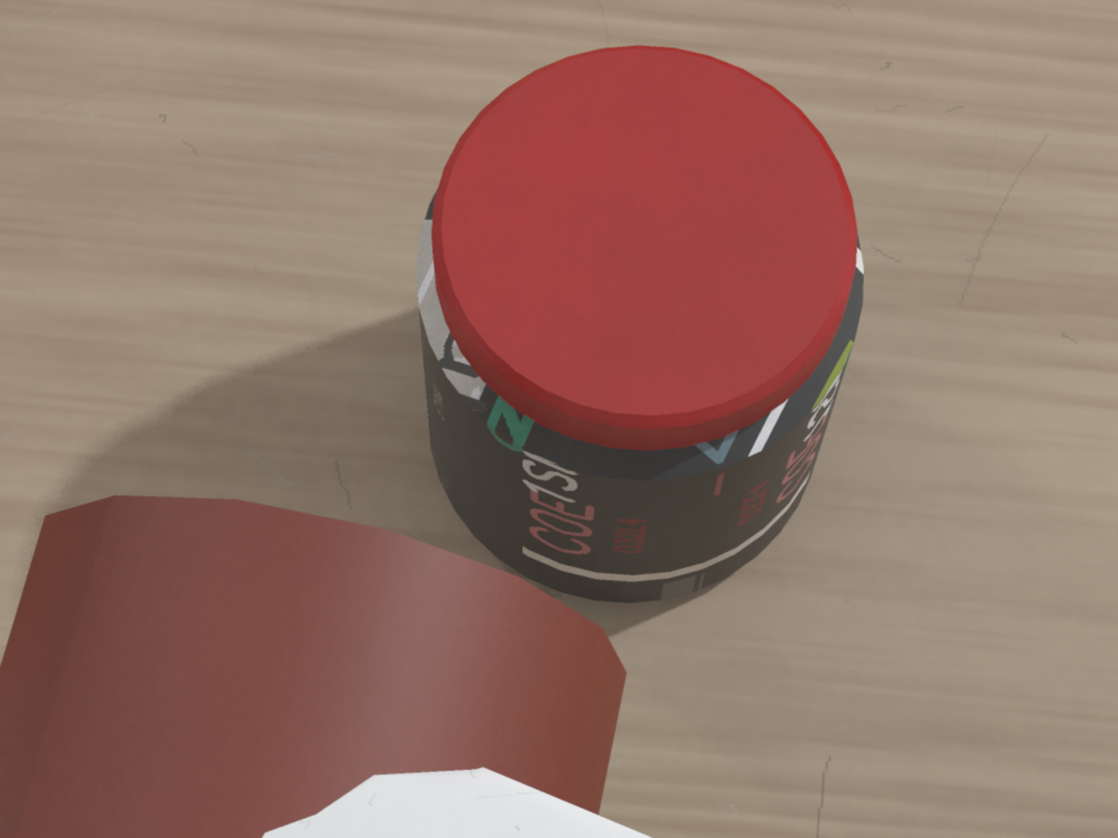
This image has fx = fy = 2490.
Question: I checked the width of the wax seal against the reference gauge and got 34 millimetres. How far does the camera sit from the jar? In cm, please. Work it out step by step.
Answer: True span ≈ 8.8 cm
Edge pixels: (421, 341), (862, 305)
Span in the image = √((862 - 421)² + (341 - 305)²) = 442 px
Distance from the camera = focal length · true span / span in the image = 2490 · 8.8 / 442 = 49.6 cm
